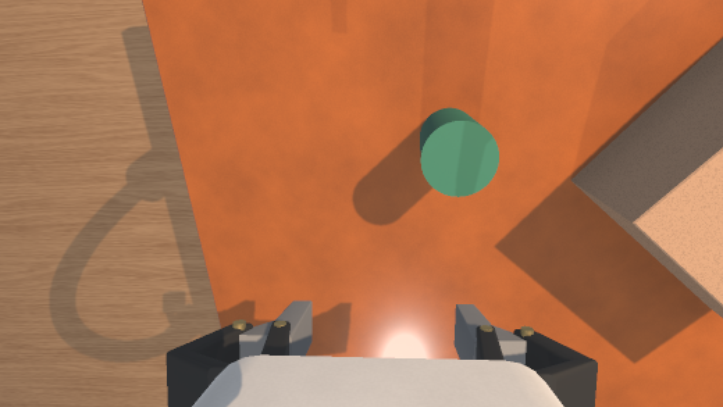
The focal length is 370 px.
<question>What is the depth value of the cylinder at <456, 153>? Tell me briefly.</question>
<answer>Depth: 7.4 inches.</answer>
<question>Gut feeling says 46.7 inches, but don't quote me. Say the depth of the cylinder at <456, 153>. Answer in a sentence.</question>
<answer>Its depth is about 7.4 inches.</answer>
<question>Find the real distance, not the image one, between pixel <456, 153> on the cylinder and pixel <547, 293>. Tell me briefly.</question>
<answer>Straight line: 6.8 inches.</answer>
